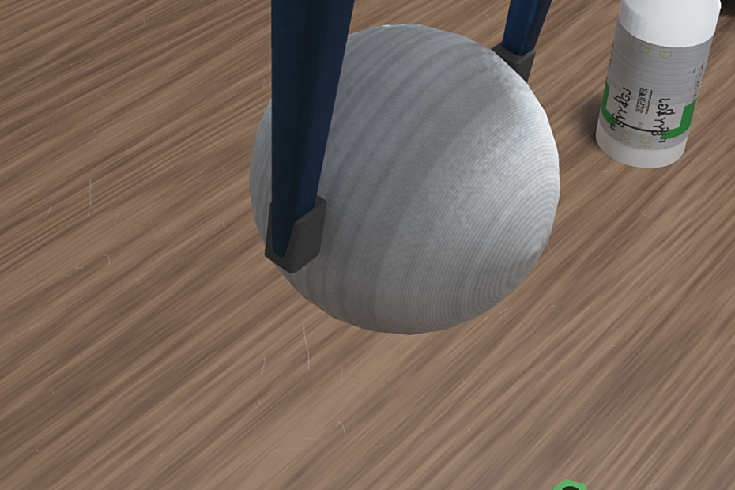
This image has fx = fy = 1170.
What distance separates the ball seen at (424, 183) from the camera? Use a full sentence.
The ball seen at (424, 183) has a depth from the camera of 220 mm.
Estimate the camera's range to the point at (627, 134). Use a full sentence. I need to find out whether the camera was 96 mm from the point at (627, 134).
The distance between the lens and the point at (627, 134) is 737 mm.
